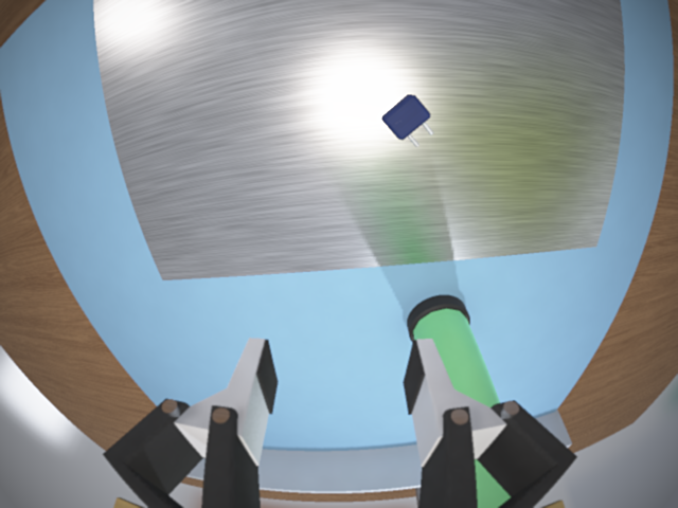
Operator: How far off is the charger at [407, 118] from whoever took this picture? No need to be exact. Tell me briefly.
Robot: The camera is 25 cm from the charger at [407, 118].
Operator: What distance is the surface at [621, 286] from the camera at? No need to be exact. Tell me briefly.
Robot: About 38 cm from the camera.
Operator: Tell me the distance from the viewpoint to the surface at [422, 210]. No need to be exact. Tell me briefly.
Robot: 32 cm, roughly.
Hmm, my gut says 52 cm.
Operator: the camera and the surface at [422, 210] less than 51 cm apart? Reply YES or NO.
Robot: YES
